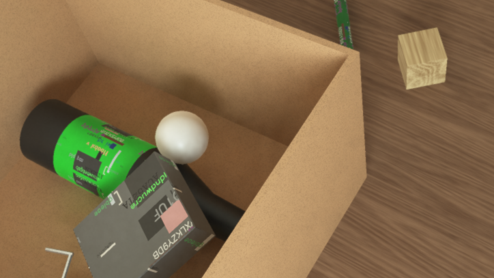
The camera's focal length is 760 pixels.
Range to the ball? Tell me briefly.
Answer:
Around 59.4 centimetres.
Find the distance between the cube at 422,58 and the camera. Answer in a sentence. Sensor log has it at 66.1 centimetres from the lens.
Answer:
The stated value is 66.1 centimetres.
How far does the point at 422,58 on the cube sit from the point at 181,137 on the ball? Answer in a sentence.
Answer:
I get 22.4 centimetres.
